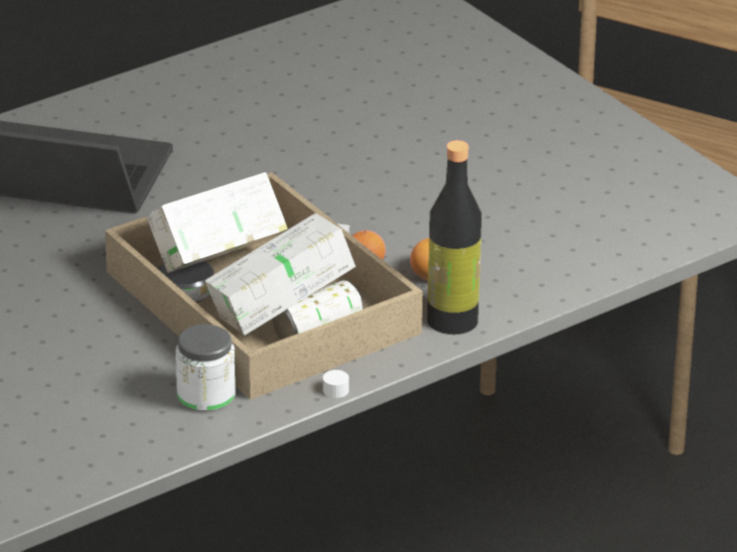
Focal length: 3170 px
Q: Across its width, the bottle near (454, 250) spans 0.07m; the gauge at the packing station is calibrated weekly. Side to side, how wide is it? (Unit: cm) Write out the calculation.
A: True size ~ 7.0 cm (from the question)
No estimate is needed, so the answer is 7.0 cm.
